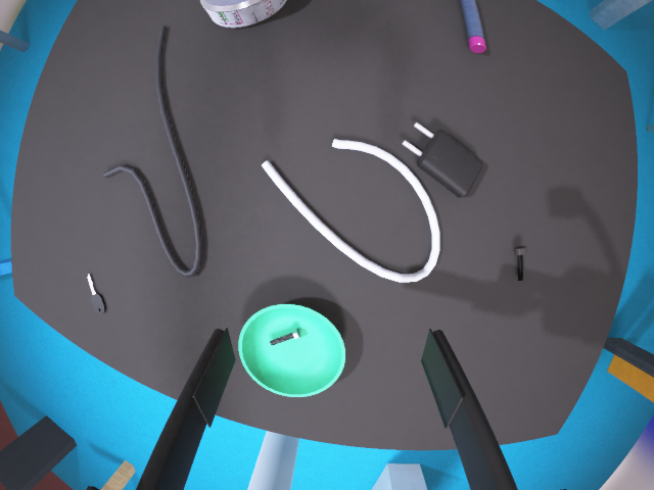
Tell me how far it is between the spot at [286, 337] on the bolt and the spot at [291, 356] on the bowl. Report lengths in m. 0.023
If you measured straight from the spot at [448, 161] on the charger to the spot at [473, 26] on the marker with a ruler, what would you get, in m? 0.152
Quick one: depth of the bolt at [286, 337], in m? 0.214
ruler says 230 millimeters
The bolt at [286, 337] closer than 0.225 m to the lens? No
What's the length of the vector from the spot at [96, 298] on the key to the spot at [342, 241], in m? 0.303
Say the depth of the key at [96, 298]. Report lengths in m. 0.244
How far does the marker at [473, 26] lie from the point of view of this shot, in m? 0.185
